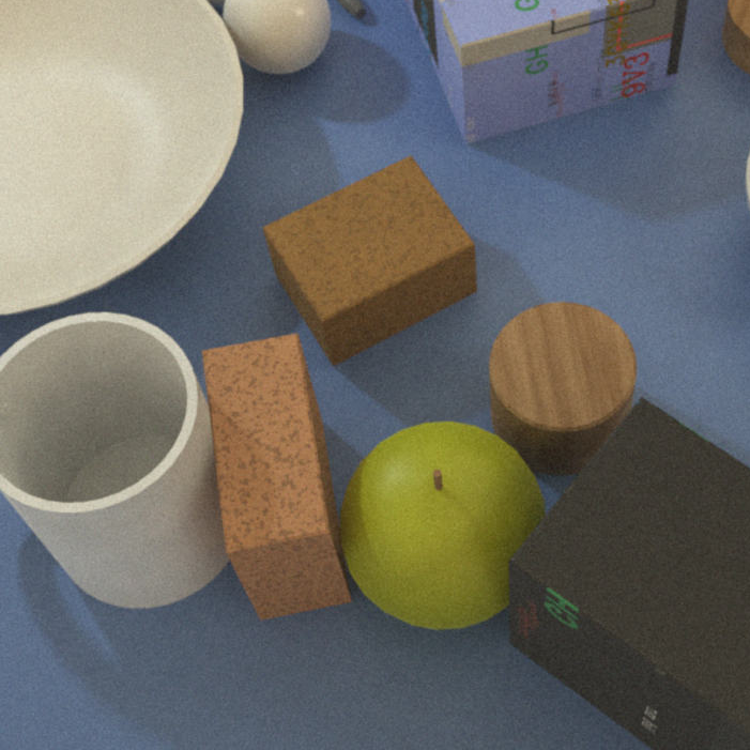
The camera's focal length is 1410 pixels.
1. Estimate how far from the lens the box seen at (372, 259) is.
49.9 cm
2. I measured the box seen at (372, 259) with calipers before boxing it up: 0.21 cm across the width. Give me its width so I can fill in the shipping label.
About 6.6 cm, going by the photo. Is 0.21 cm a typo?
